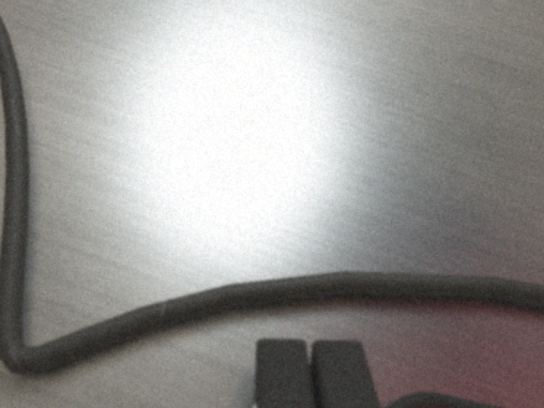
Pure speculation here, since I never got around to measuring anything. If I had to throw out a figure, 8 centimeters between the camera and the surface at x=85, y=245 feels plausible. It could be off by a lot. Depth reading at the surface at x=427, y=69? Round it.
14 centimeters
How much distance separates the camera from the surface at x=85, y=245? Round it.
9 centimeters
